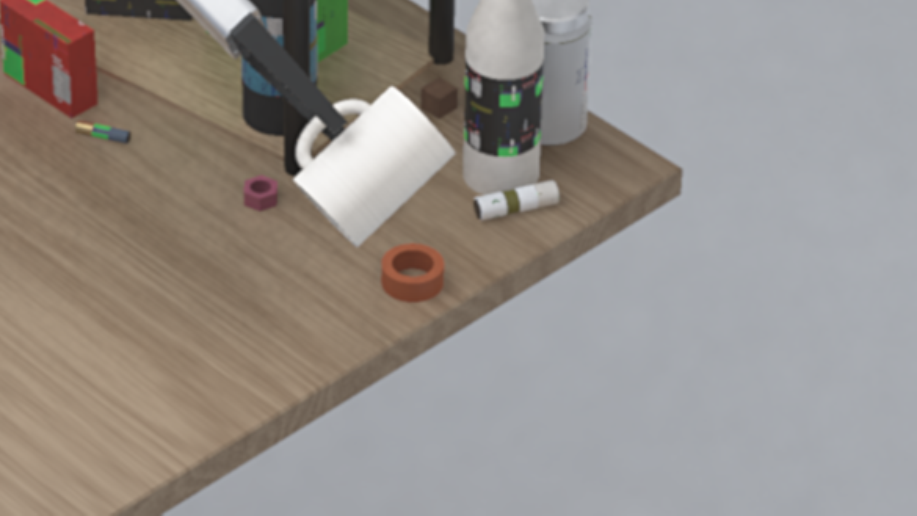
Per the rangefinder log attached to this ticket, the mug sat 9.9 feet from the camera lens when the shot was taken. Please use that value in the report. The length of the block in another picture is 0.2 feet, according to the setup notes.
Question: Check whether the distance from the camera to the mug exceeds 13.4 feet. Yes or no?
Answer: no

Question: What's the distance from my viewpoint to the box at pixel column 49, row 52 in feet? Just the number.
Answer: 11.2

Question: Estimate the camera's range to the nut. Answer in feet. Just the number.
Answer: 11

